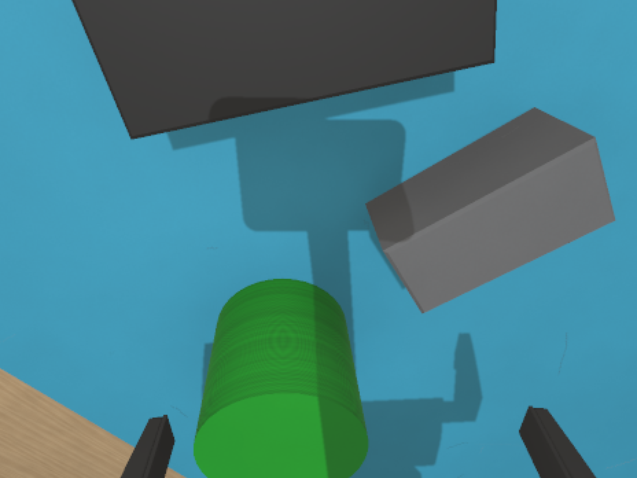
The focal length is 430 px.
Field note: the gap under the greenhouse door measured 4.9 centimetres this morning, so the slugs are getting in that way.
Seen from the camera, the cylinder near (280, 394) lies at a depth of 11.9 centimetres.
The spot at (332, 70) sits 10.2 centimetres from the camera.
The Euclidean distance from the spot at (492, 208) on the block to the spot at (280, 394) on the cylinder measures 7.8 centimetres.
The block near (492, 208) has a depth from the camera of 12 centimetres.
